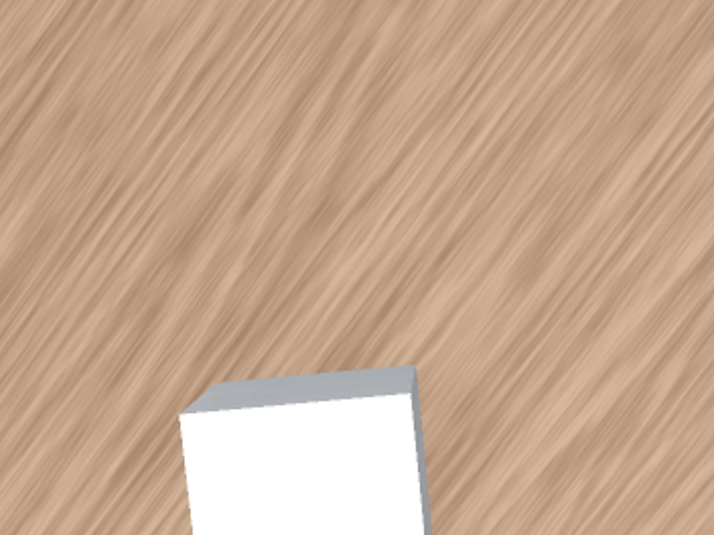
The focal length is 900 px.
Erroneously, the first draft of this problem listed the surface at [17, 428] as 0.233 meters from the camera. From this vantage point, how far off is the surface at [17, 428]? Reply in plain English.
The camera depth at the surface at [17, 428] is 0.272 meters.
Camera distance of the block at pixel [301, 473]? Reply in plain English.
Relative to the camera, the block at pixel [301, 473] sits at a depth of 0.227 meters.
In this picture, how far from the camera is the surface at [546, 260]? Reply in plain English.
The surface at [546, 260] is at a depth of 0.252 meters.
